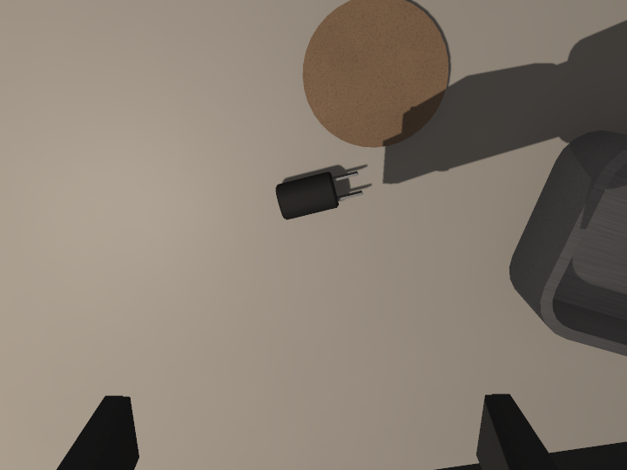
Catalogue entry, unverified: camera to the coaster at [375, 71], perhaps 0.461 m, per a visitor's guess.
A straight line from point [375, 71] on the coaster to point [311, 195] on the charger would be 0.083 m long.
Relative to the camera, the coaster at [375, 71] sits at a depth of 0.297 m.
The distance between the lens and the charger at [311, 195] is 0.305 m.
